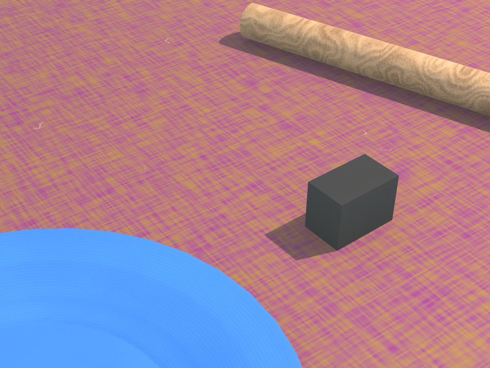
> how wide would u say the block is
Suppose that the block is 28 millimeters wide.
28 millimeters
